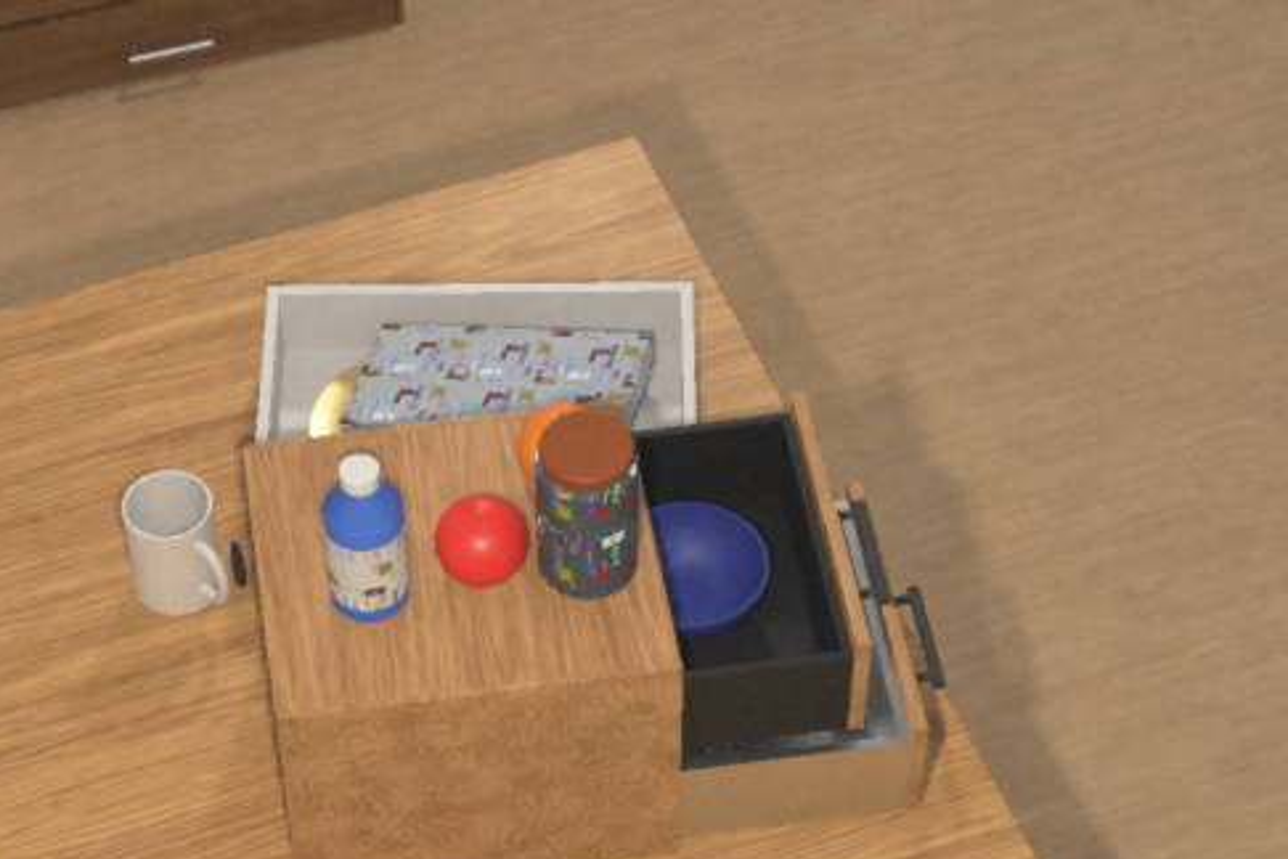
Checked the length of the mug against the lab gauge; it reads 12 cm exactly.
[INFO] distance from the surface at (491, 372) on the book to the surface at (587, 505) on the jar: 48 cm
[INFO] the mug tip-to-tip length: 12 cm
